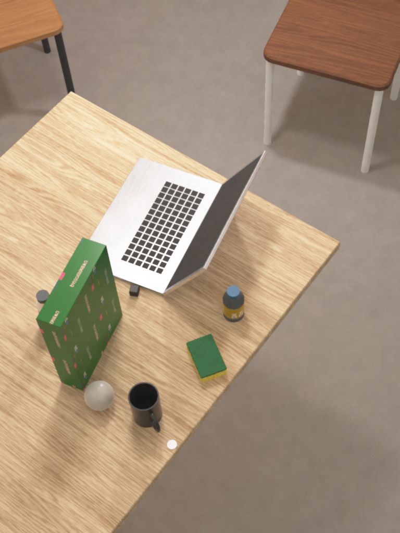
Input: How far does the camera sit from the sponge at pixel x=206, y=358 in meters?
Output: 2.06 metres
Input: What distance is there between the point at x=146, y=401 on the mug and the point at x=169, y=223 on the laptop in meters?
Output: 0.48 metres
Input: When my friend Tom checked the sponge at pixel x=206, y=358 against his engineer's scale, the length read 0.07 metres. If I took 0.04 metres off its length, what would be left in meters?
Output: 0.03 metres
